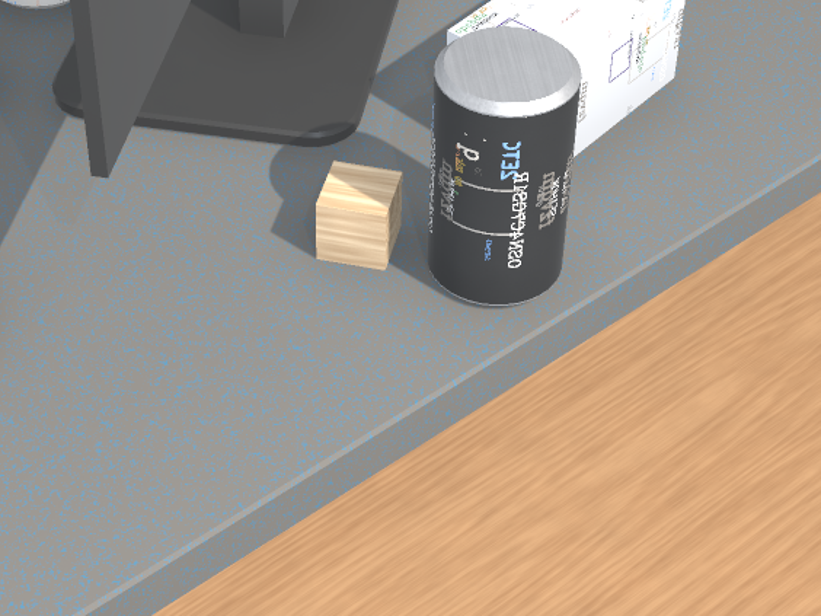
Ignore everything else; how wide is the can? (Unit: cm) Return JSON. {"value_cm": 6.5}
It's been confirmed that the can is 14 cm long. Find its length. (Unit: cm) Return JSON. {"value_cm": 14}
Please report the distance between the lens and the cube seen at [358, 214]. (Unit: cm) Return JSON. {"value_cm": 94.7}
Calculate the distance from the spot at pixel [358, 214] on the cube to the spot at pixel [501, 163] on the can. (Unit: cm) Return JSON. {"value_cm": 9.7}
